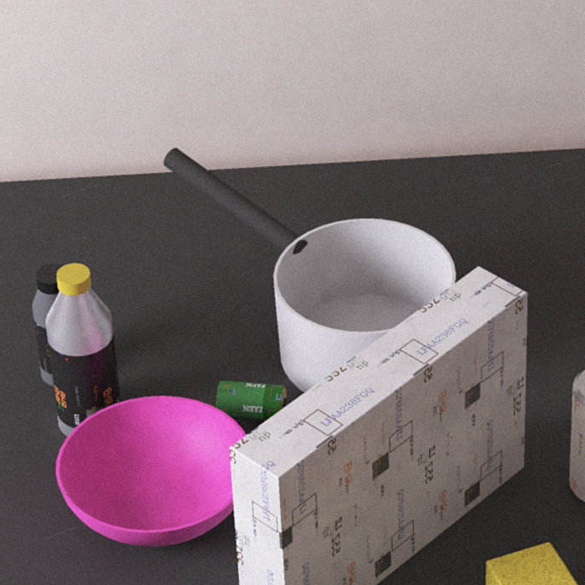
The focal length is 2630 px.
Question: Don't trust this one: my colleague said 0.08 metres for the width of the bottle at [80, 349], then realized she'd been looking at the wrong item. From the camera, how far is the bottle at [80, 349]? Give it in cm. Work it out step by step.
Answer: Real span ≈ 5.9 cm
Edges: (49, 352), (114, 344)
Span in the image = √((114 − 49)² + (352 − 344)²) = 65 px
Depth = focal length × real span / span in the image = 2630 × 5.9 / 65 = 238.7 cm
